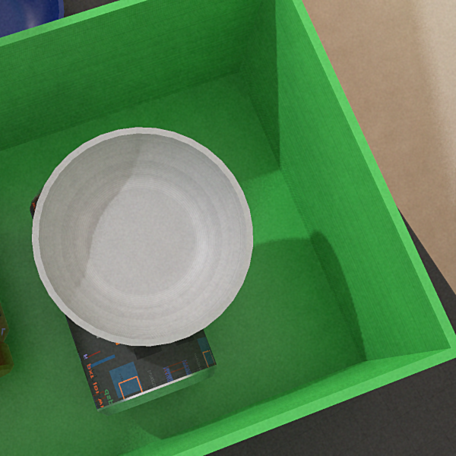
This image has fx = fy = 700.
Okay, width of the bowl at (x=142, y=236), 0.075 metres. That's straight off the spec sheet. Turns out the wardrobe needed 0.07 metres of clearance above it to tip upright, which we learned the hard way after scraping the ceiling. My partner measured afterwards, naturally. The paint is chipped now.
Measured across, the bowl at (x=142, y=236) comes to 0.075 metres.
